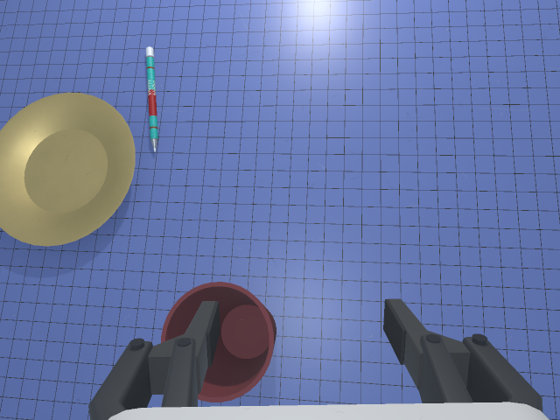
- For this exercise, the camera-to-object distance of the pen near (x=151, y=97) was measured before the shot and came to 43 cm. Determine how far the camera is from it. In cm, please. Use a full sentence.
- The range from the camera to the pen near (x=151, y=97) is 43 cm.
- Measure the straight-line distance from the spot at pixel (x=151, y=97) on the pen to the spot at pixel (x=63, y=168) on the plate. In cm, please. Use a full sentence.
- The straight-line distance between the spot at pixel (x=151, y=97) on the pen and the spot at pixel (x=63, y=168) on the plate is 11.5 cm.
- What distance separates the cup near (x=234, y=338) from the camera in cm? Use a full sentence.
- The cup near (x=234, y=338) has a depth from the camera of 37.1 cm.
